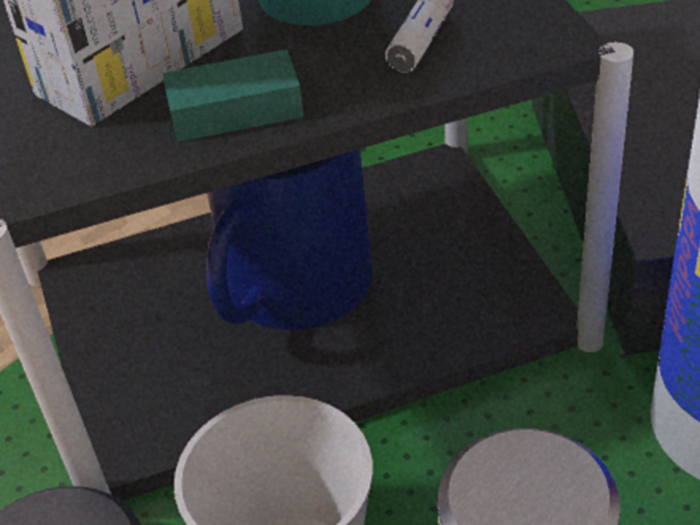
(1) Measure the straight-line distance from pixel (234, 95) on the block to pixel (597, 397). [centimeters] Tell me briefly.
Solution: Just about 25.7 cm.
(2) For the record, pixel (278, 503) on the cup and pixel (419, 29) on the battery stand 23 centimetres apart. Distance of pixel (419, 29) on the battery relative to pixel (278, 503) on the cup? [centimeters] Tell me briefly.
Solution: Straight line: 23 cm.
